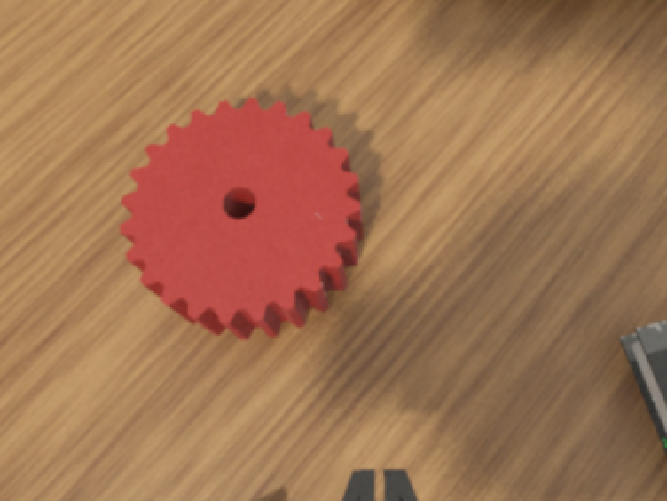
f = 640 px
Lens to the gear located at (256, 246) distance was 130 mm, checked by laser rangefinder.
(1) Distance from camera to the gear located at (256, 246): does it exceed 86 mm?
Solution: Yes.
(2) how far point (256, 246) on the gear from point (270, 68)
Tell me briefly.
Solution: Straight line: 58 mm.
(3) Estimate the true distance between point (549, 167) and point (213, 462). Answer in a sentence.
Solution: I get 100 mm.
